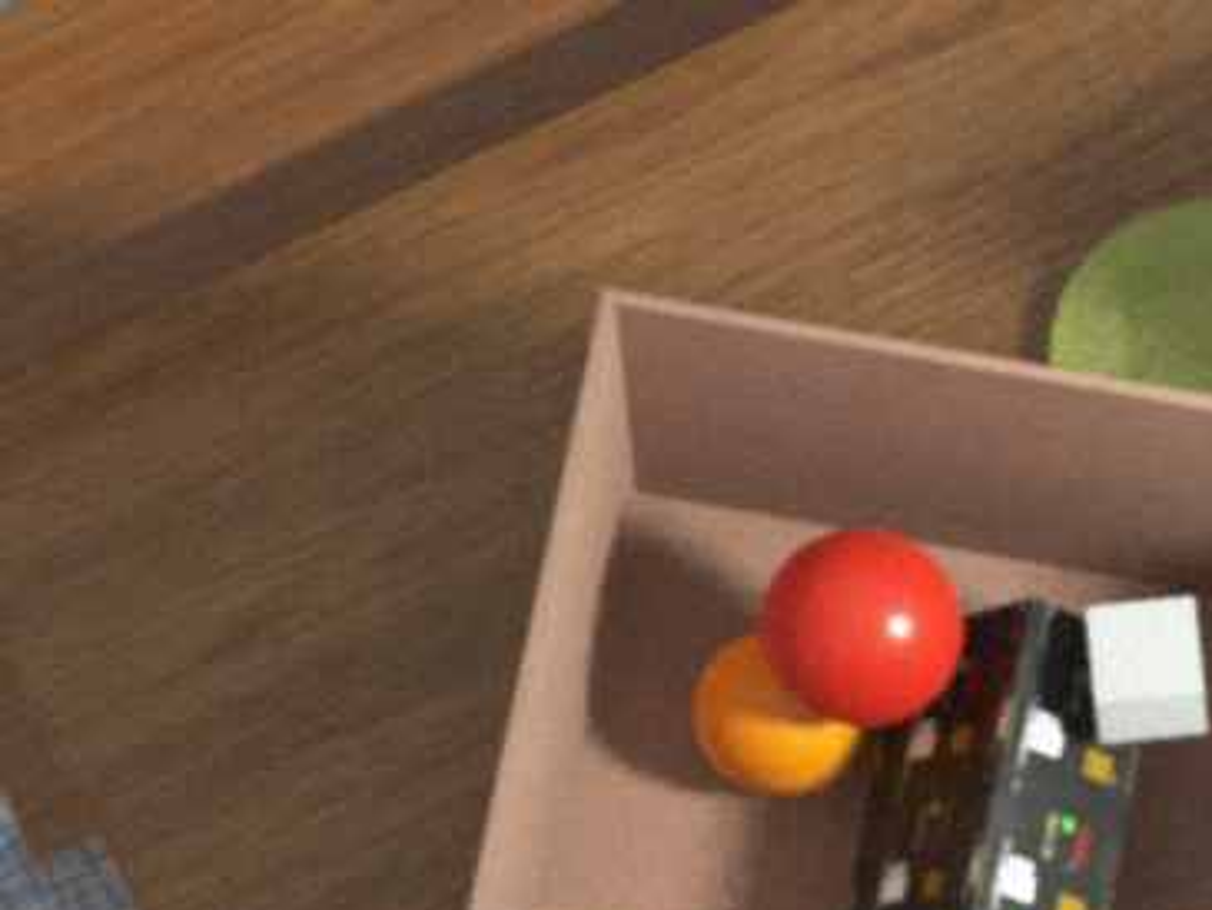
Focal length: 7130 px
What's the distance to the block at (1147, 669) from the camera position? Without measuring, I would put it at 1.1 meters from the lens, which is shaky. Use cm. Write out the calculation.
Real size ≈ 4.2 cm
Endpoints: (1093, 675), (1199, 665)
Size in pixels = √((1199 − 1093)² + (675 − 665)²) = 106 px
Distance from the camera = focal length × real size / size in pixels = 7130 × 4.2 / 106 = 282.5 cm
